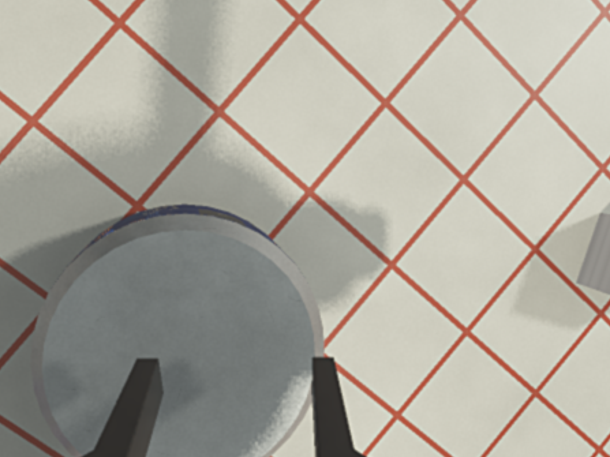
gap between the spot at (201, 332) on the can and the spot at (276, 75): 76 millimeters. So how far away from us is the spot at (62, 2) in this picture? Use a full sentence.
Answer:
Relative to the camera, the spot at (62, 2) sits at a depth of 142 millimeters.
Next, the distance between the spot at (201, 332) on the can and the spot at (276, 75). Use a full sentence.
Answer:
Measured in 3D, the distance from the spot at (201, 332) on the can to the spot at (276, 75) is 76 millimeters.
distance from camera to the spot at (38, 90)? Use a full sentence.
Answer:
The spot at (38, 90) is at a depth of 144 millimeters.
